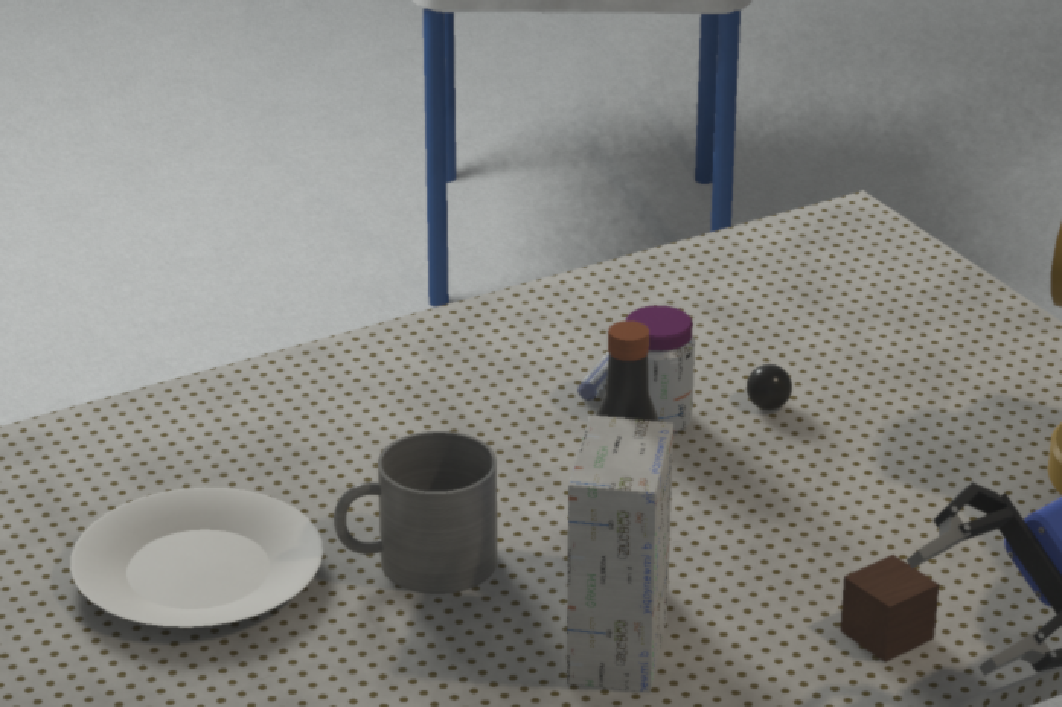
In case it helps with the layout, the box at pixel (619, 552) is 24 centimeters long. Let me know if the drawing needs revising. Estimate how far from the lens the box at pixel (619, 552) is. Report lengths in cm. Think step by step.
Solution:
Real span ≈ 24.0 cm (your figure)
Edges: (613, 688), (622, 419)
Span in the image = √((622 − 613)² + (688 − 419)²) = 269 px
Focal length ≈ 2810 px
Depth = focal length × real span ÷ span in the image = 2810 × 24.0 ÷ 269 = 250.7 cm
